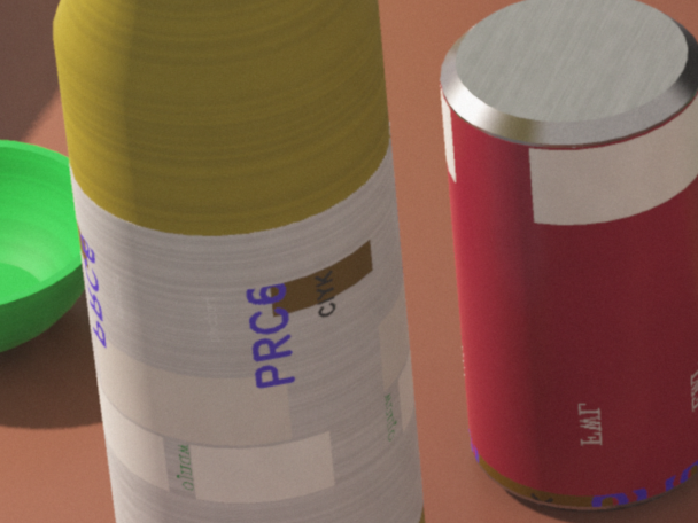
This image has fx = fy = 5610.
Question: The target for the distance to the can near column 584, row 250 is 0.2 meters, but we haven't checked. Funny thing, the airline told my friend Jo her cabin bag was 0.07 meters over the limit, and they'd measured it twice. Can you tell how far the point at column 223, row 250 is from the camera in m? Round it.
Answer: Approximately 1.3 meters.

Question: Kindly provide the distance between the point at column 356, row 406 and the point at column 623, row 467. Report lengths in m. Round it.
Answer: Approximately 0.1 meters.

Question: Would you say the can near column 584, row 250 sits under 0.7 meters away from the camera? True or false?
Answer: False.

